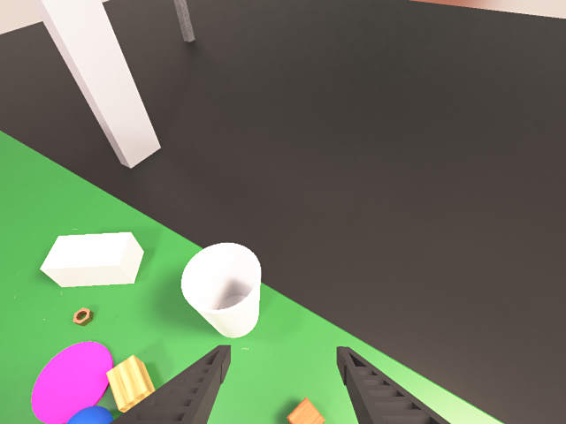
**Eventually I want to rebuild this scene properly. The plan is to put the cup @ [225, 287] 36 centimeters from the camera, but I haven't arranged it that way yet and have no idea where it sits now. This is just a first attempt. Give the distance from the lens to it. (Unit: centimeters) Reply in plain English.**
Roughly 40.3 centimeters.

